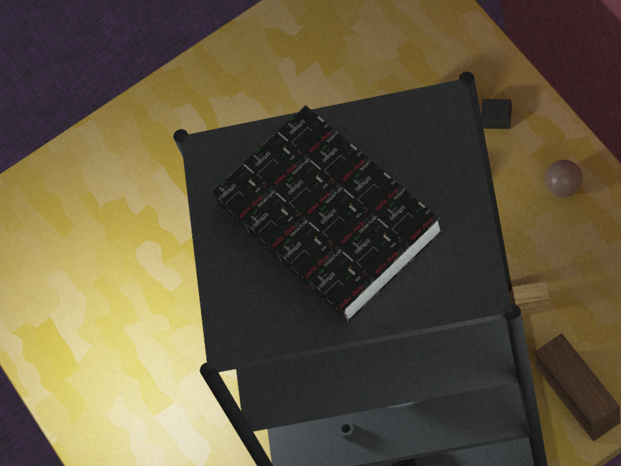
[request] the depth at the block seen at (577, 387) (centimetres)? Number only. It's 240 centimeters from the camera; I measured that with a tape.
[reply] 240
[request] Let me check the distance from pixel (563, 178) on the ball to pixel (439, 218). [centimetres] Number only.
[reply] 61
